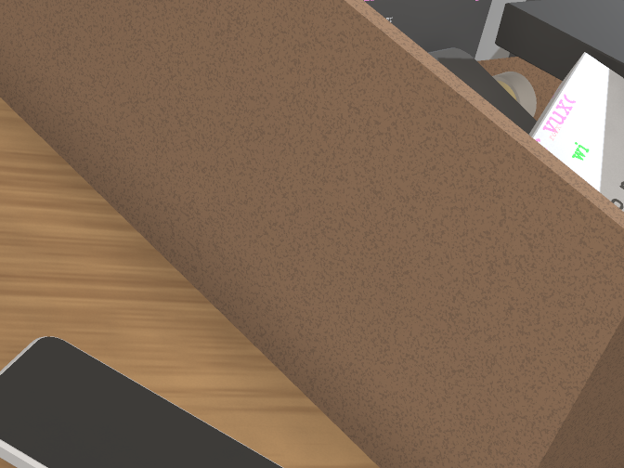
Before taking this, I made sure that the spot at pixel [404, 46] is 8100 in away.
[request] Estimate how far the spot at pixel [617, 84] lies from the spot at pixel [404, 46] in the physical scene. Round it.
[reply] 6 in
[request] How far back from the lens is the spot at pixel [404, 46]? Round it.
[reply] It looks closer to 30 in, so I'd double-check that 8100 in.
